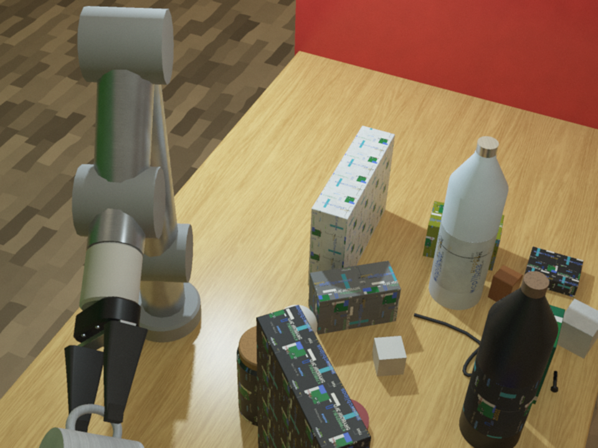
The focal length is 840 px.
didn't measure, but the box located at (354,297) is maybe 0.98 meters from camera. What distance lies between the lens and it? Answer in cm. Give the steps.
True span ≈ 9.8 cm
Edge pixels: (349, 266), (359, 327)
Span in the image = √((359 - 349)² + (327 - 266)²) = 62 px
Distance = focal length × true span / span in the image = 840 × 9.8 / 62 = 132.8 cm
